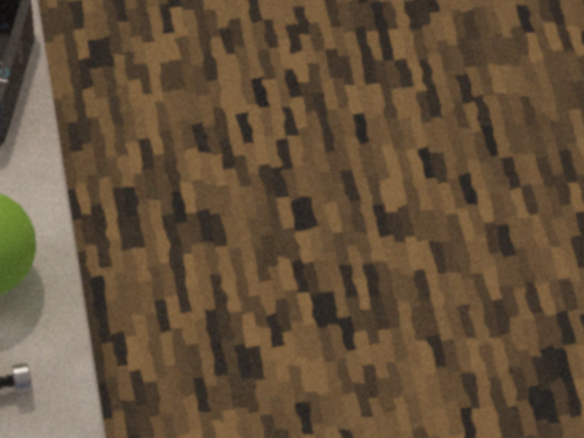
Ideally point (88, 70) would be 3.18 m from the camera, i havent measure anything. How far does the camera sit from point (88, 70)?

About 3.4 m

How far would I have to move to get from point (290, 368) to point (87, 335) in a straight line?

About 1.11 m

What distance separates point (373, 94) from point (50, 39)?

About 0.41 m

